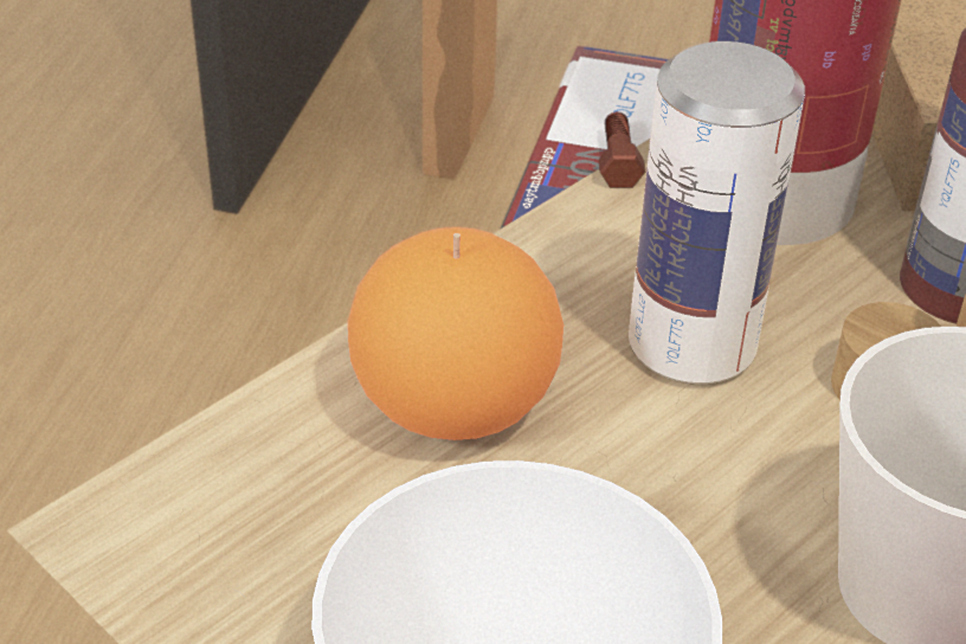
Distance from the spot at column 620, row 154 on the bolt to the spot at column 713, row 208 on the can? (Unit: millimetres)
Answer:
157 mm
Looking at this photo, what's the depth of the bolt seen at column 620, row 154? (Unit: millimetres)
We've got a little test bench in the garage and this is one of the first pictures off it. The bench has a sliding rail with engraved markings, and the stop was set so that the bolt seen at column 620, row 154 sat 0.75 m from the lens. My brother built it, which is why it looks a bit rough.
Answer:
750 mm
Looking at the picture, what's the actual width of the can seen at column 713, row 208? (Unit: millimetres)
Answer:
52 mm
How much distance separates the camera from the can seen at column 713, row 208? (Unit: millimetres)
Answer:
598 mm
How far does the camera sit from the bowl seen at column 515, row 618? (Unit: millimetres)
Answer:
568 mm
